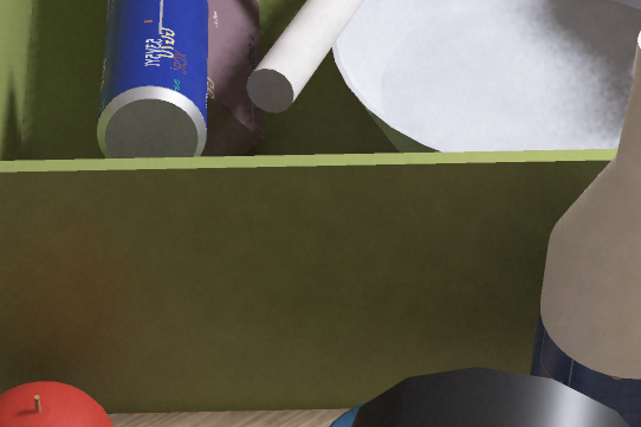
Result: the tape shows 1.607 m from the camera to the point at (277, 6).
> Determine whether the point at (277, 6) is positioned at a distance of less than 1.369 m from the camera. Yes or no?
no
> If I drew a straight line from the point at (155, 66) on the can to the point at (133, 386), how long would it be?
0.208 m
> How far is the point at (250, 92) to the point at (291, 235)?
0.109 m
